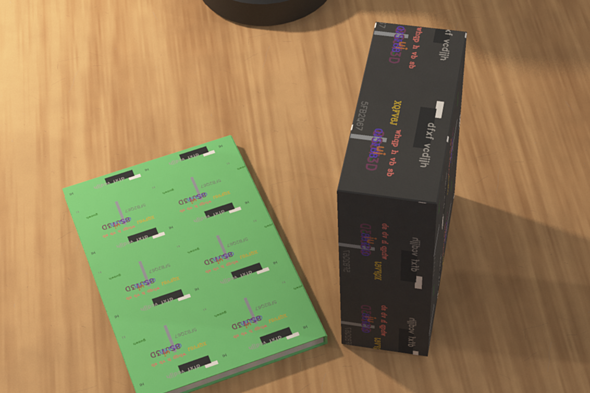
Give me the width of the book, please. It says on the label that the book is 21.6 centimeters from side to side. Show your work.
Real size ~ 21.6 cm (given)
There's nothing to calculate: the width is 21.6 cm.
